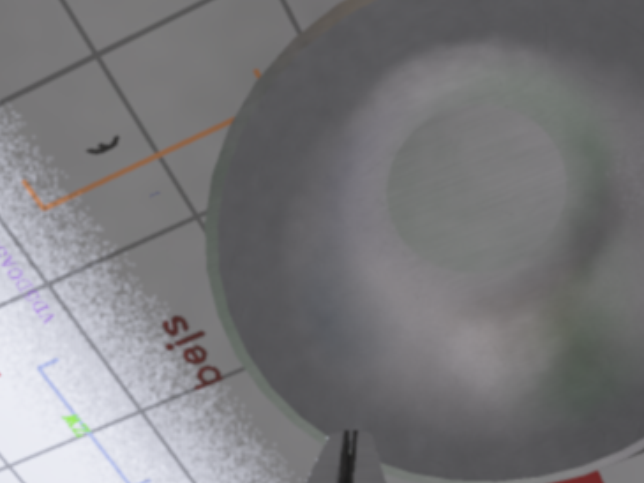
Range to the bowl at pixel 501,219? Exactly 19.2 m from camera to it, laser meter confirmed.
19.2 m can't be right. It looks like about 19.2 cm.
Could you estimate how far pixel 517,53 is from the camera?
It's about 16.3 cm away.
